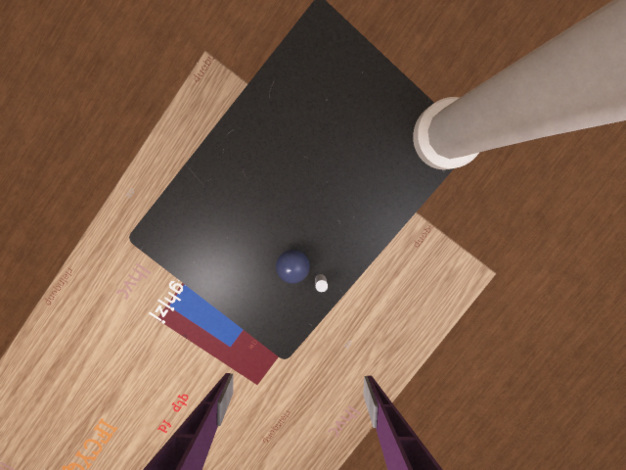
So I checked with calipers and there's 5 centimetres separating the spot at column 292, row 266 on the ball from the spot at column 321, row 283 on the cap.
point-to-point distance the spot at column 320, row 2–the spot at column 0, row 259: 162 centimetres
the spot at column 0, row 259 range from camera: 124 centimetres
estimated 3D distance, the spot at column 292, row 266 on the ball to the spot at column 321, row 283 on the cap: 5 centimetres
